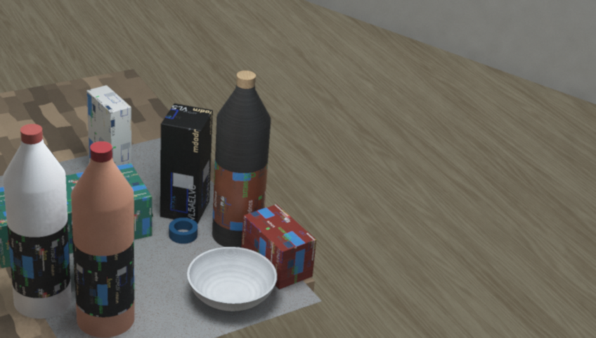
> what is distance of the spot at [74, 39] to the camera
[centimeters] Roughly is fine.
approx. 448 centimetres
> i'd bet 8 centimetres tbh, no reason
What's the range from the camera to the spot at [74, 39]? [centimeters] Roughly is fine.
approx. 448 centimetres
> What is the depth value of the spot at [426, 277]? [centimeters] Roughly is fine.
approx. 334 centimetres
